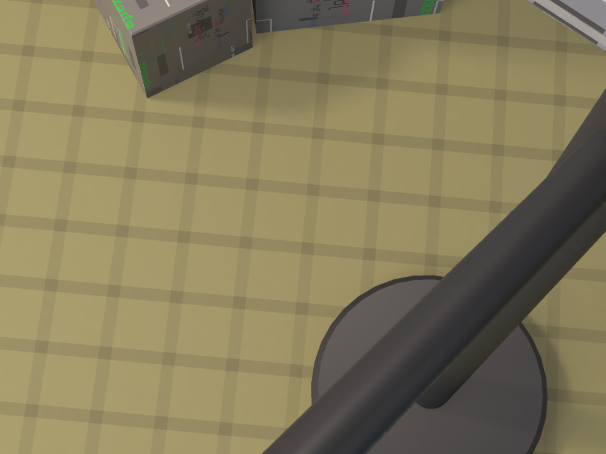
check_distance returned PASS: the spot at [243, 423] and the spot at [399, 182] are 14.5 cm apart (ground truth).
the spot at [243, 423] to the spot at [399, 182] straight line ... 14.5 cm
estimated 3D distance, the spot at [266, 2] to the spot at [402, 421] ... 21.7 cm
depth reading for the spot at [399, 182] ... 60.5 cm
